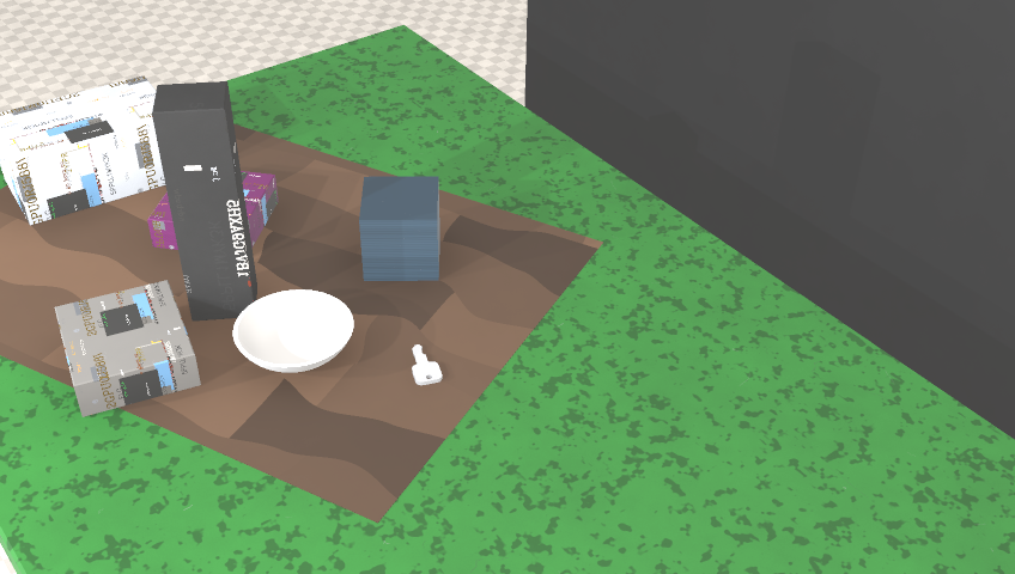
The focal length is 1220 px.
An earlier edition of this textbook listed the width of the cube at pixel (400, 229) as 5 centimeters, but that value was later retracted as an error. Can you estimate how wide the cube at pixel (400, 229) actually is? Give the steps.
Distance from the camera ≈ 86.9 cm
Endpoints: (360, 229), (439, 229)
Size in pixels = 439 − 360 = 79 px
Real size = distance from the camera × size in pixels / focal length = 86.9 × 79 / 1220 = 5.6 cm
